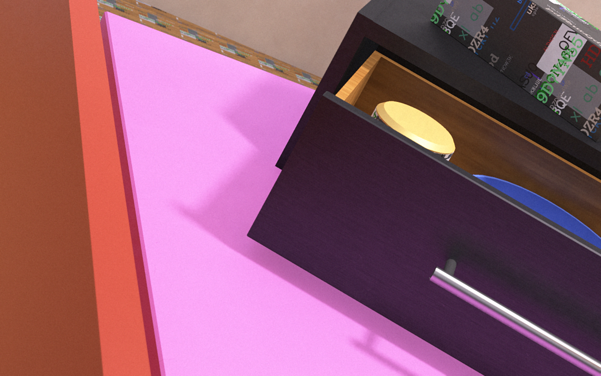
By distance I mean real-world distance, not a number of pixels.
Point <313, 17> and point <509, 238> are 346.2 centimetres apart.
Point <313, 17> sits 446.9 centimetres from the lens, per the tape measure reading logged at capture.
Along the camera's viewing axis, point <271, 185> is 105.3 centimetres out.
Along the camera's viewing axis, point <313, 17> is 446.9 centimetres out.
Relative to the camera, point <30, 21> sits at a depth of 91.2 centimetres.
